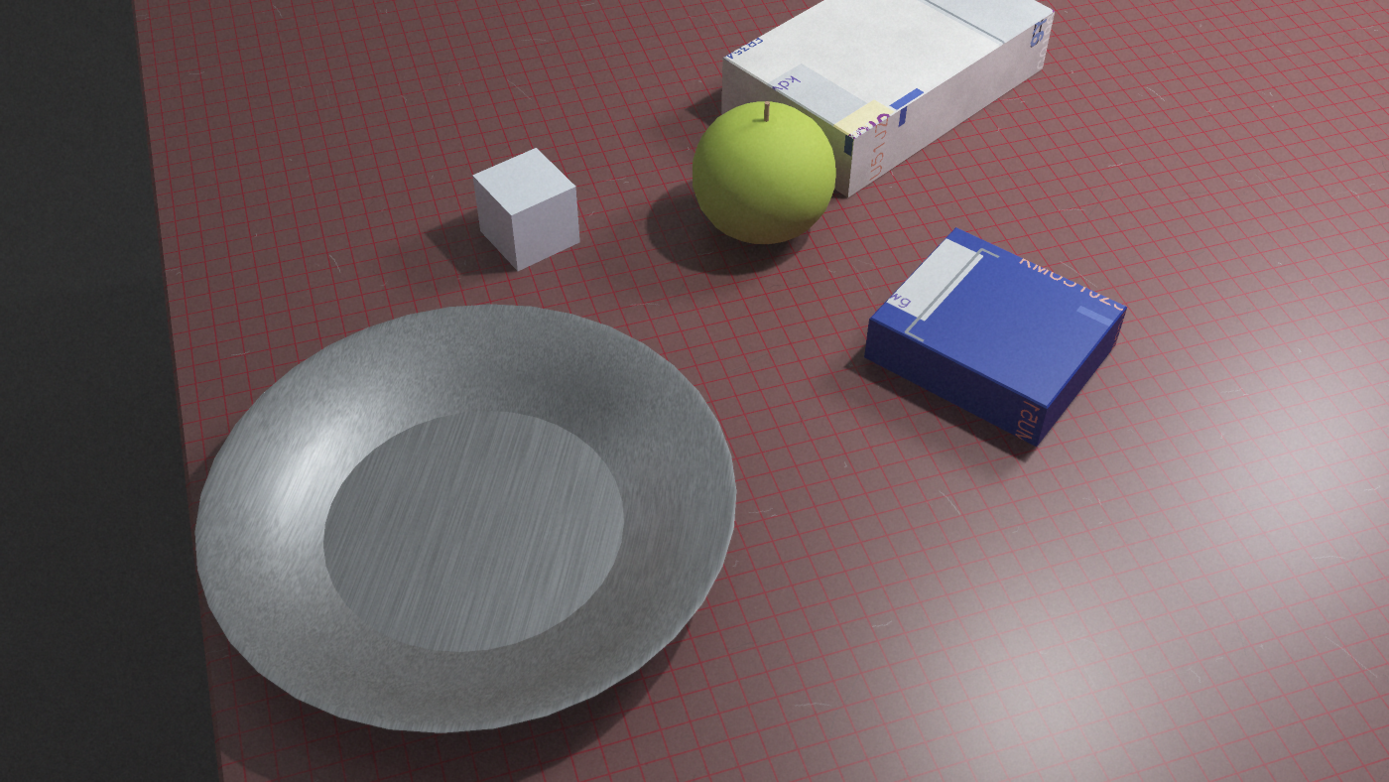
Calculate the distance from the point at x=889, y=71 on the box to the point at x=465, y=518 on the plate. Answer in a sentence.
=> The 3D distance between the point at x=889, y=71 on the box and the point at x=465, y=518 on the plate comes to 33.2 cm.
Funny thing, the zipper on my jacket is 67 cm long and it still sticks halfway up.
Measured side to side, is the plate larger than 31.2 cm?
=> no
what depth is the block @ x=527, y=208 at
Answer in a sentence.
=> The distance from the camera to the block @ x=527, y=208 is 70.3 cm.
